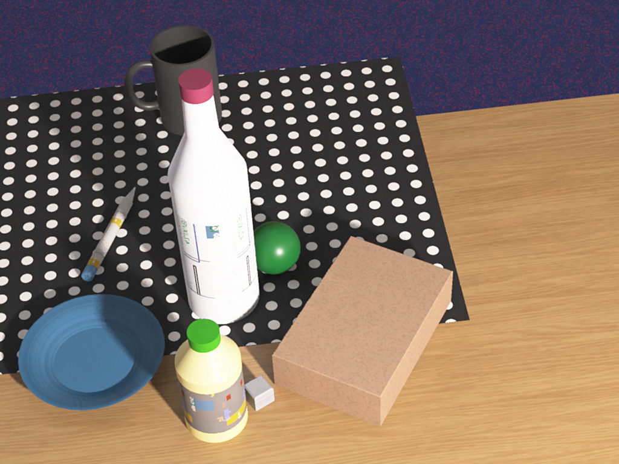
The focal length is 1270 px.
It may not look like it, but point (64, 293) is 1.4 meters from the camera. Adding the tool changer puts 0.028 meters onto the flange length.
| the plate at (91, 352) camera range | 1.3 meters |
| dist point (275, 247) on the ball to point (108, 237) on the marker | 0.2 meters |
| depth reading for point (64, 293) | 1.4 meters |
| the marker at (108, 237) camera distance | 1.4 meters |
